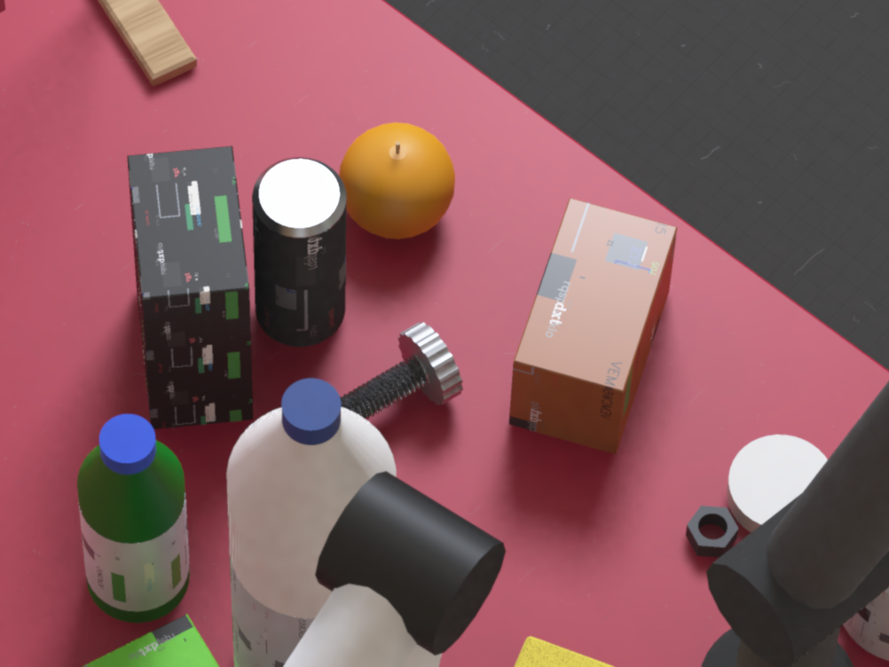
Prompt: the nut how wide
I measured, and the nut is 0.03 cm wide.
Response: About 0.03 meters, going by the photo. Is 0.03 cm a typo?

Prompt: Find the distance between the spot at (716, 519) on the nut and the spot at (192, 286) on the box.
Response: That's roughly 0.34 meters.

